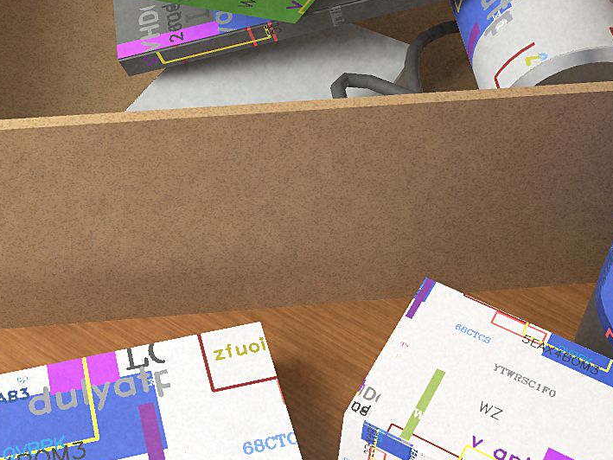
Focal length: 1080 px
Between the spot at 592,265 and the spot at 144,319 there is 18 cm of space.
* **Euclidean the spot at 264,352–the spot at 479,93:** 11.9 cm
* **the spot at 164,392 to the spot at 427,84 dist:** 21.6 cm
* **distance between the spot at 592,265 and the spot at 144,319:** 18 cm
